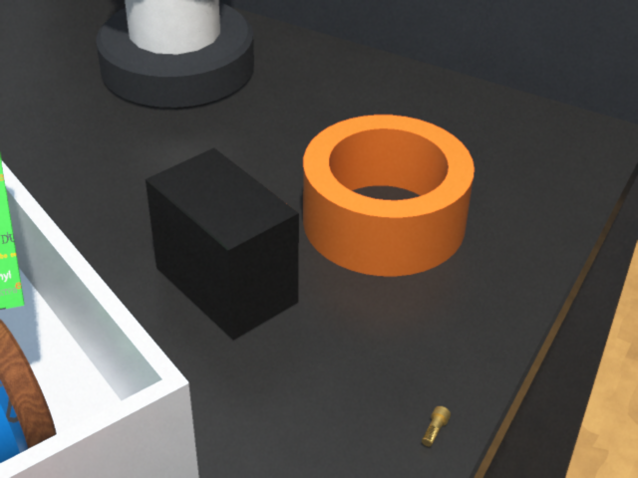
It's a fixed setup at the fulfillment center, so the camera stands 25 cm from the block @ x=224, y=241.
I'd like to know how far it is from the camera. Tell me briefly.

Using the given value, 25 cm.

